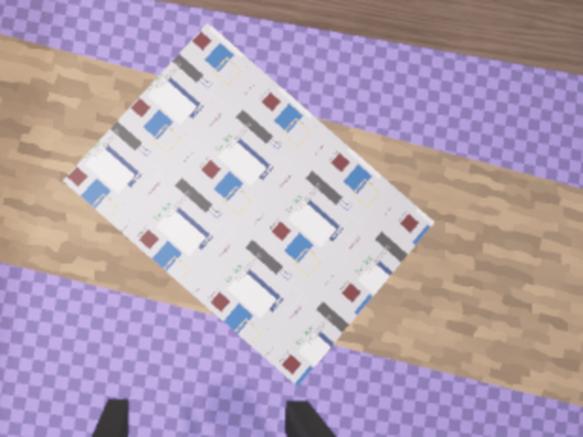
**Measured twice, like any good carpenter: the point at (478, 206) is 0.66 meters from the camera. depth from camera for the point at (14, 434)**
~0.454 meters

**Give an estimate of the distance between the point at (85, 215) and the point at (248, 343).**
~0.251 meters

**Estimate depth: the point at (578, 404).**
~0.664 meters

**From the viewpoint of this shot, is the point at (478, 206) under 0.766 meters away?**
Yes

